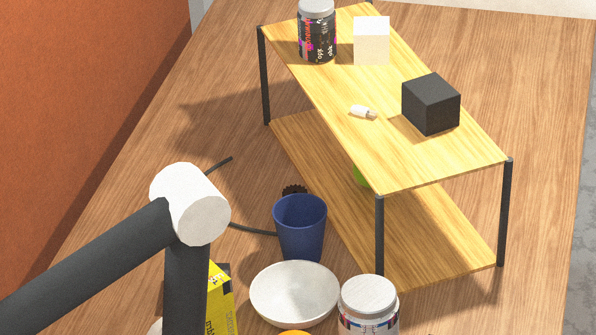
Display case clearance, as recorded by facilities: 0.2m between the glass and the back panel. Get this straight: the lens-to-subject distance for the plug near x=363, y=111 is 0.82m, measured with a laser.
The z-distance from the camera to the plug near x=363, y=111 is 0.82m.
